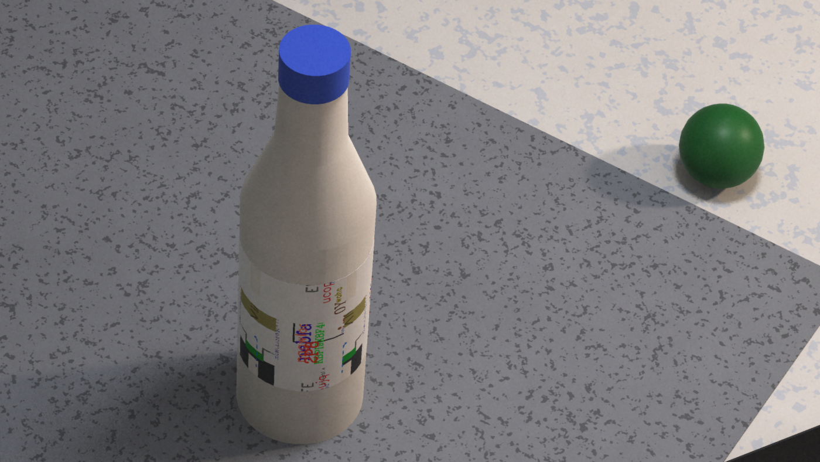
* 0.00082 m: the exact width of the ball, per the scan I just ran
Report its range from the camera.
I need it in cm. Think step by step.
0.00082 m can't be right, so I'll go by the picture.
Actual size ≈ 4.2 cm
Edge pixels: (679, 152), (763, 140)
Apparent size = √((763 − 679)² + (152 − 140)²) = 85 px
Focal length ≈ 3050 px
Depth = focal length × actual size ÷ apparent size = 3050 × 4.2 ÷ 85 = 150.7 cm
